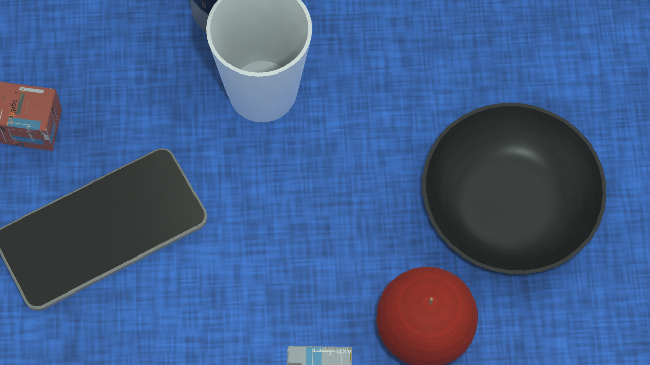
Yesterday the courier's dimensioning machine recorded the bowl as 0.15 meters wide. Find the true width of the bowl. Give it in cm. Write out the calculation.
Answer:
Physical size ~ 15.0 cm (from the question)
Answer: 15.0 cm
